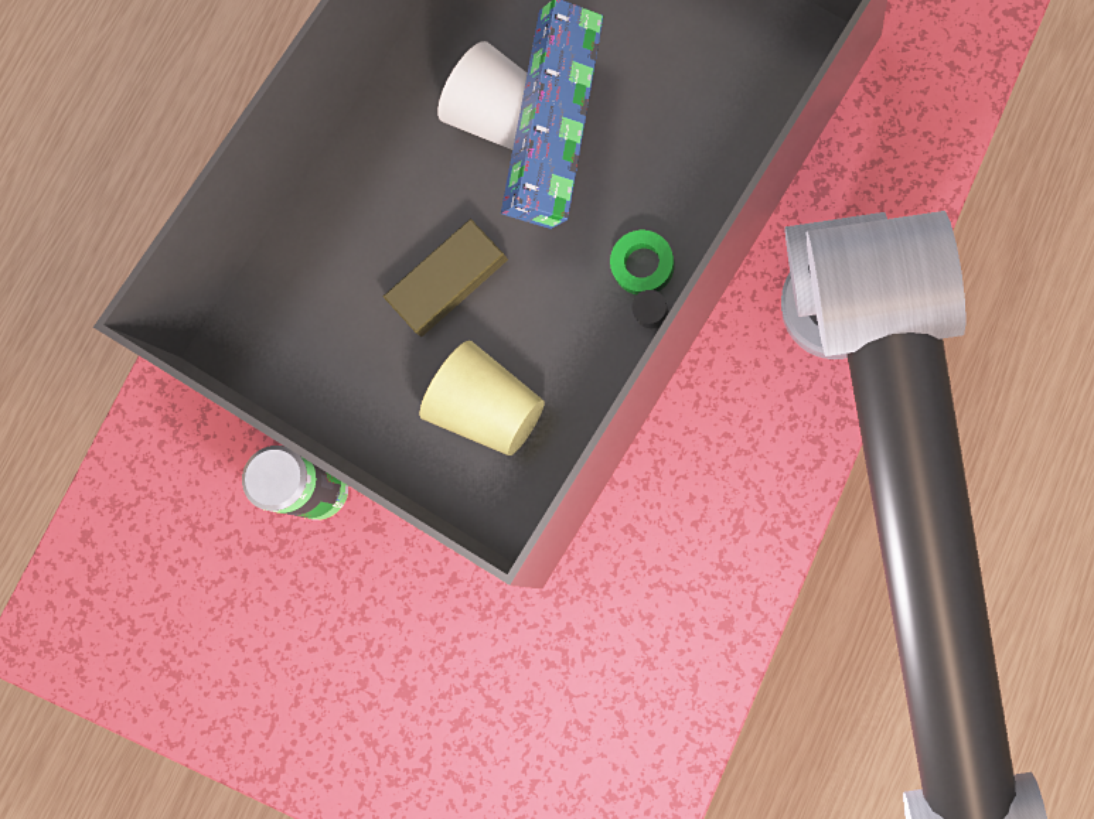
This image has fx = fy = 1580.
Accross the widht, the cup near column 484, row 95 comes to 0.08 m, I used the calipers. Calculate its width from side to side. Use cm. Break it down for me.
True size ≈ 8.0 cm (as stated)
So the width is 8.0 cm.
